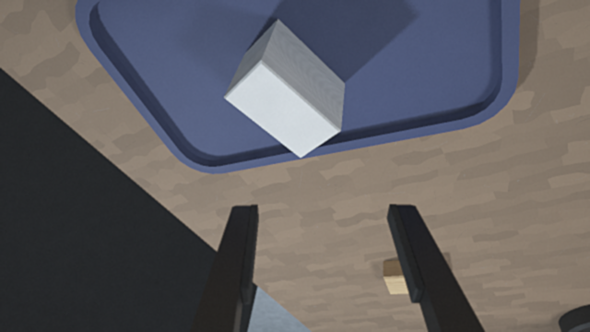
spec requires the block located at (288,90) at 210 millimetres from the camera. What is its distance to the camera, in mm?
182

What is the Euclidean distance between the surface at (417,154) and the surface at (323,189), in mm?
82

